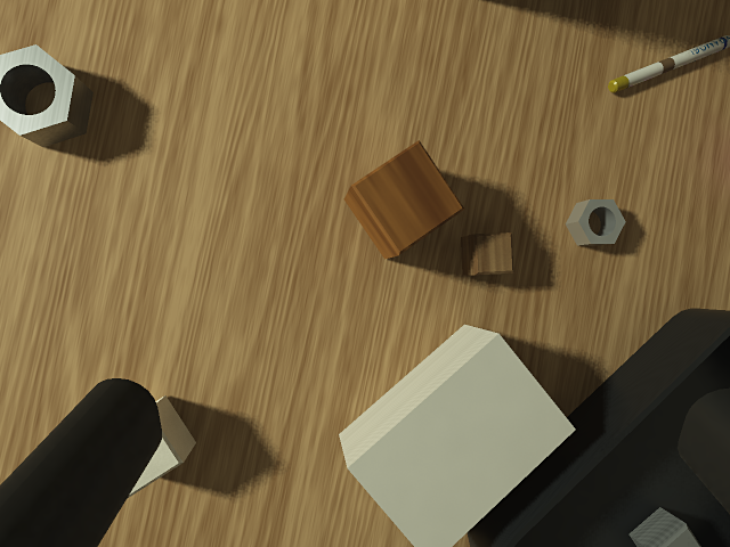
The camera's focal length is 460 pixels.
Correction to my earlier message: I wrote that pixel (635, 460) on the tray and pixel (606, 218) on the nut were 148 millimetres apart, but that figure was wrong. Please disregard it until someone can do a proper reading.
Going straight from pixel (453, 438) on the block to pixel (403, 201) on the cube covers 115 millimetres.
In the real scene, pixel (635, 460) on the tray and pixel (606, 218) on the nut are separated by 147 millimetres, point to point.
